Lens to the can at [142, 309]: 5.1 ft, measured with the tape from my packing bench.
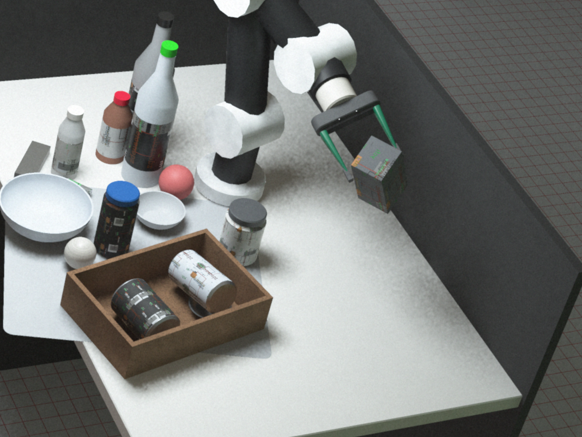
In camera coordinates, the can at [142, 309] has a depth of 5.1 ft.
